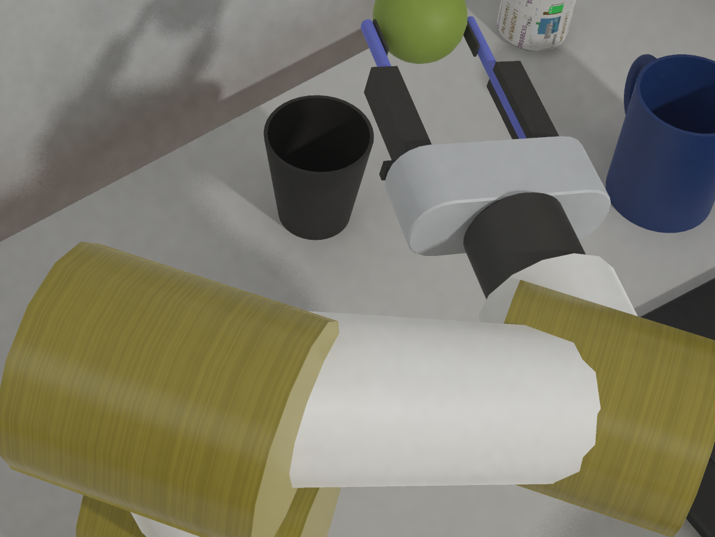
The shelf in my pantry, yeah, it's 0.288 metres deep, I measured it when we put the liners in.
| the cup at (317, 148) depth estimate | 1.072 metres |
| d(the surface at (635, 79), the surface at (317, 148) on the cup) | 0.275 metres |
